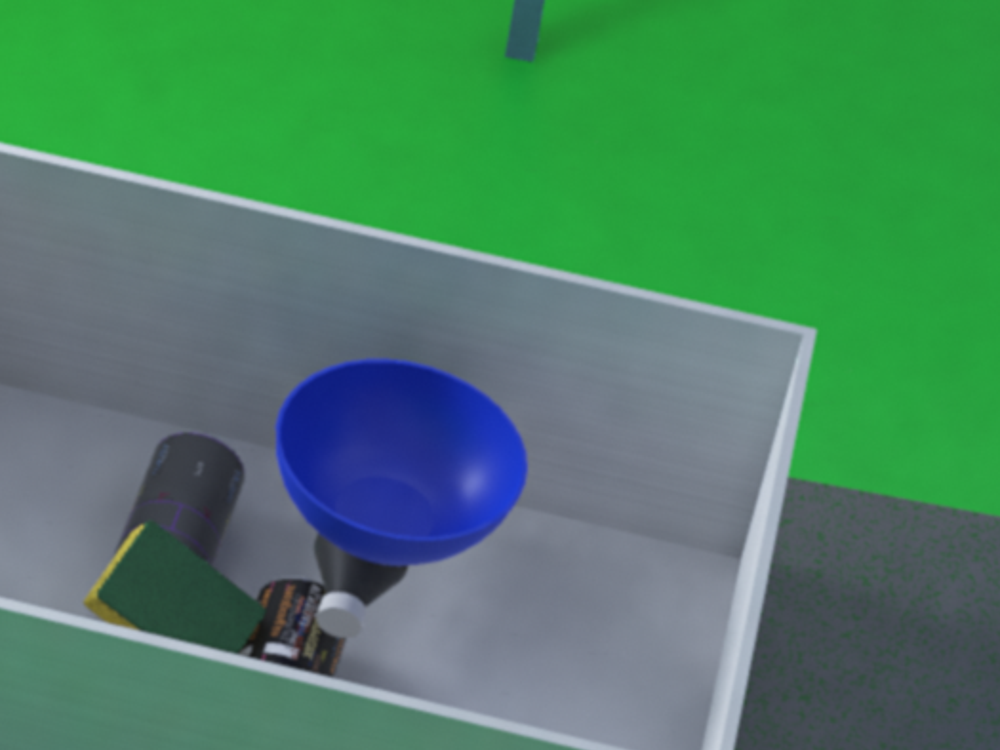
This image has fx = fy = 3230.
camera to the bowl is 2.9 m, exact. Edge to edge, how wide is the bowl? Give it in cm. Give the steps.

Distance = 290.0 cm (your figure)
Edges: (279, 462), (526, 462)
Size in pixels = 526 − 279 = 247 px
Real size = distance × size in pixels / focal length = 290.0 × 247 / 3230 = 22.2 cm
